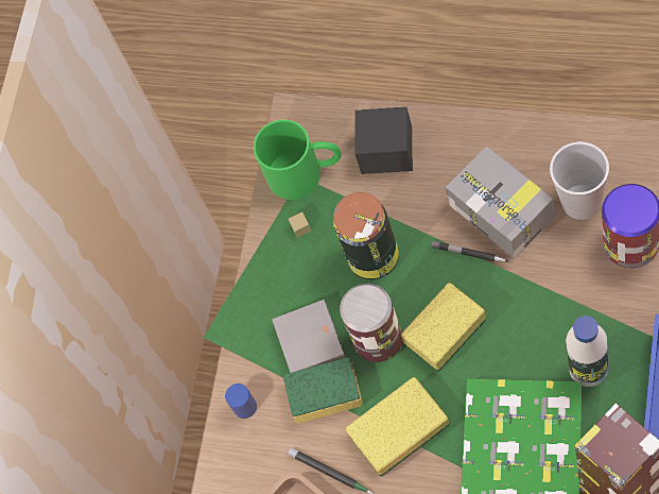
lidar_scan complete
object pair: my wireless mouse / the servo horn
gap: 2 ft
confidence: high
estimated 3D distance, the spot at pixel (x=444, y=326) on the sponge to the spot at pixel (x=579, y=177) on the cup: 0.9 ft
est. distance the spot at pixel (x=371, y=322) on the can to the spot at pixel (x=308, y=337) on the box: 0.5 ft
